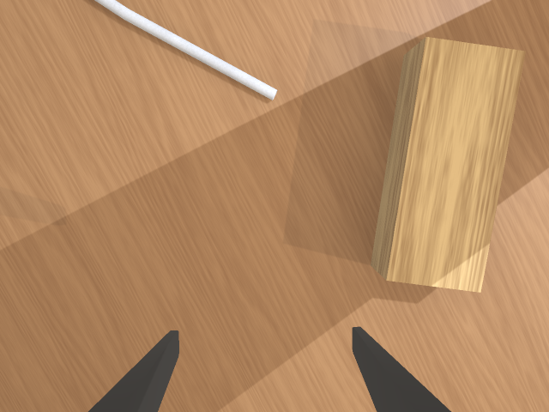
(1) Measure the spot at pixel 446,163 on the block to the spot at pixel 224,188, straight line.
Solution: 11.4 cm
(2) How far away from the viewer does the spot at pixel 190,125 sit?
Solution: 21.4 cm
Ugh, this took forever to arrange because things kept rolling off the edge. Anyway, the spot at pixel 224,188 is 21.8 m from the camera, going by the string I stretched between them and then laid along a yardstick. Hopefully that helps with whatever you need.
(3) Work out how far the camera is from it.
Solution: 21.8 m can't be right. It looks like about 21.8 cm.
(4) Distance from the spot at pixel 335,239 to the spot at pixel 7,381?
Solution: 20.5 cm
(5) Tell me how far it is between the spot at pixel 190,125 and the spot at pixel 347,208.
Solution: 9.7 cm
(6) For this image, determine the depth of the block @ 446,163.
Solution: 18.8 cm
